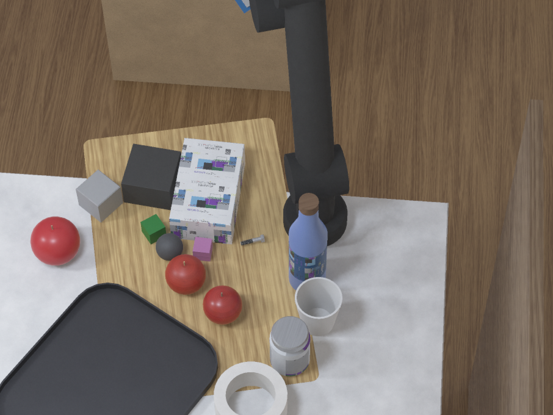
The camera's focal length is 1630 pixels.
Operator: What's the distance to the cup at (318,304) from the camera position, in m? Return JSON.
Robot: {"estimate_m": 2.6}
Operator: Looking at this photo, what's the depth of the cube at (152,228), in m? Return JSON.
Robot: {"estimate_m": 2.66}
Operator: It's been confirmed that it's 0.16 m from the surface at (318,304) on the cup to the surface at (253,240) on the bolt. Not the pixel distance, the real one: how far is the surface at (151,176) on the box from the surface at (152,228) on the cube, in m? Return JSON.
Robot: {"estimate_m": 0.09}
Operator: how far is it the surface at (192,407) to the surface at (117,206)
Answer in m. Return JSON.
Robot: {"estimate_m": 0.39}
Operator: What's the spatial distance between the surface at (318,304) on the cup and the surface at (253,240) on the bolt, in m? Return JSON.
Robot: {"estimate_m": 0.16}
